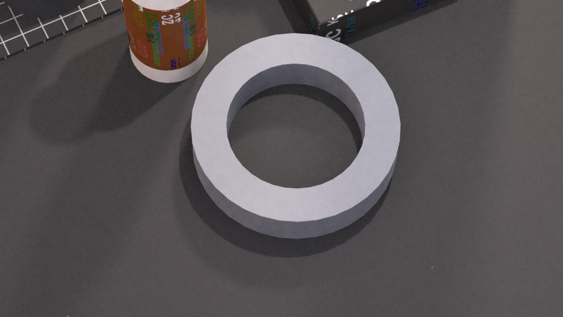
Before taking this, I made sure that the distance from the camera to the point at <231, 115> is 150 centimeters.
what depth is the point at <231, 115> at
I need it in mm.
1500 mm
